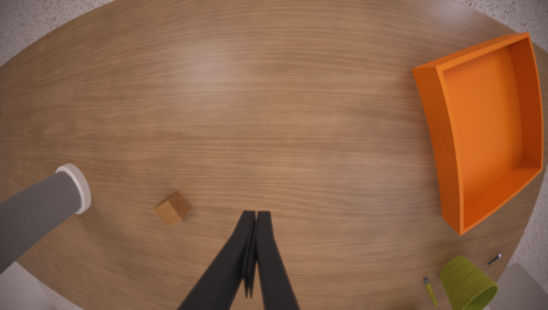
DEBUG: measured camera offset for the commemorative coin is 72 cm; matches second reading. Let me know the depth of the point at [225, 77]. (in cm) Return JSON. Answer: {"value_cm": 23}
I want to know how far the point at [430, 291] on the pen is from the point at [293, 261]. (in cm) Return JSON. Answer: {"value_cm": 29}
